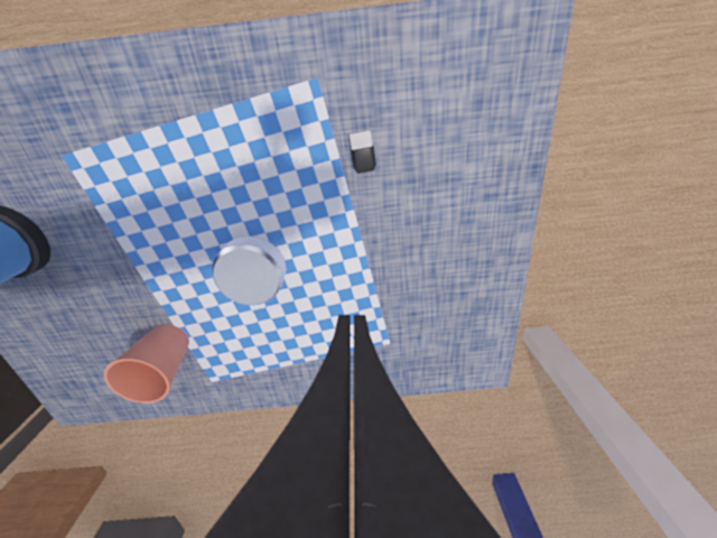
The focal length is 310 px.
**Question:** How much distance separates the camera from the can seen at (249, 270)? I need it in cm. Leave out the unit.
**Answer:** 37.8

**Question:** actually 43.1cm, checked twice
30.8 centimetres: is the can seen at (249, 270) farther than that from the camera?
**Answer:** Yes

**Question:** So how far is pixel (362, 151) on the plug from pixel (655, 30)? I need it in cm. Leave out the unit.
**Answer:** 151.1

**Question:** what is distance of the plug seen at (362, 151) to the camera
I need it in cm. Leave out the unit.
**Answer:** 38.4

